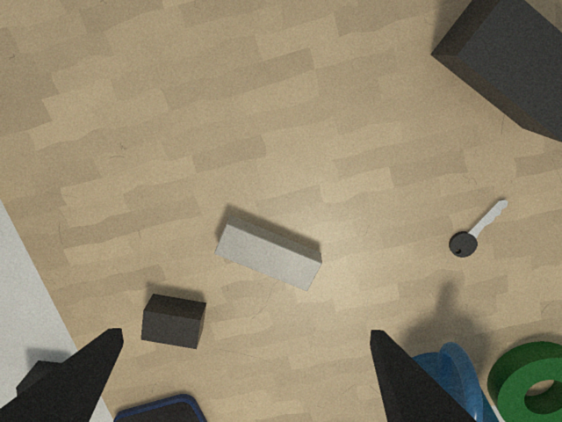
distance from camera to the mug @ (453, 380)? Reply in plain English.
Roughly 0.308 meters from the viewpoint.
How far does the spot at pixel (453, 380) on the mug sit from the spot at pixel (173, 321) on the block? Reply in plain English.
~0.199 meters
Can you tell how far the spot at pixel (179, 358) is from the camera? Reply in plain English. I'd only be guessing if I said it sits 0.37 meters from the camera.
Roughly 0.345 meters.
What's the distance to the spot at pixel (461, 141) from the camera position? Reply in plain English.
0.28 meters, roughly.
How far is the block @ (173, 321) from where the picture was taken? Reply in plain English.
The depth is 0.307 meters.
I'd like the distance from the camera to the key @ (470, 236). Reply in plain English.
About 0.298 meters.
